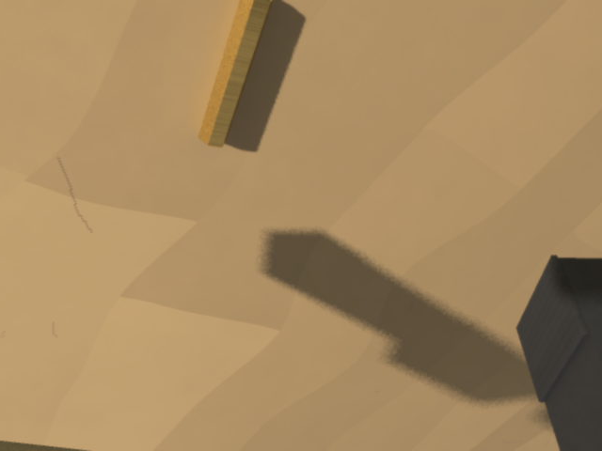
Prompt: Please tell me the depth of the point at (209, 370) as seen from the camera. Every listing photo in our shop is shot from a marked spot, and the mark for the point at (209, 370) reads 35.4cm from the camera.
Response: 35.4cm, as you mentioned.

